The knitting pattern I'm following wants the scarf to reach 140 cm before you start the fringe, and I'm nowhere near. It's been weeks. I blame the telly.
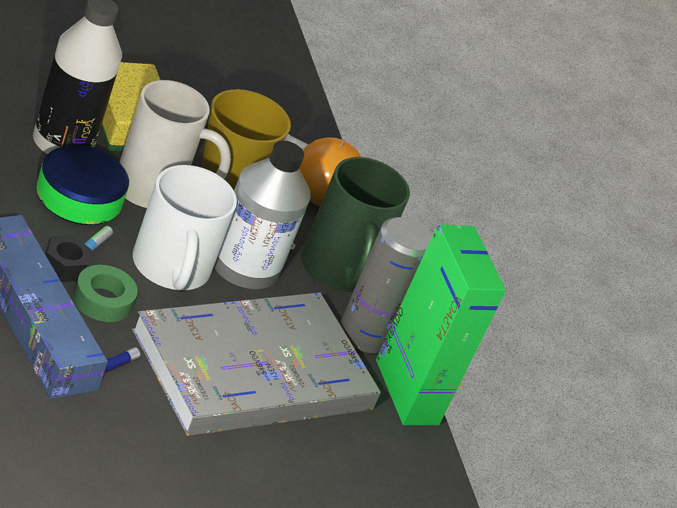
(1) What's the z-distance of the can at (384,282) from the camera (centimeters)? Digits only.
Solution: 186
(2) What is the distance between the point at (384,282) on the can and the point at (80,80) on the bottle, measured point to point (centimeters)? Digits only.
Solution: 35
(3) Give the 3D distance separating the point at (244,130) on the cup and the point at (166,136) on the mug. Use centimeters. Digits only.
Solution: 15
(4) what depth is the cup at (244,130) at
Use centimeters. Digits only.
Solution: 205
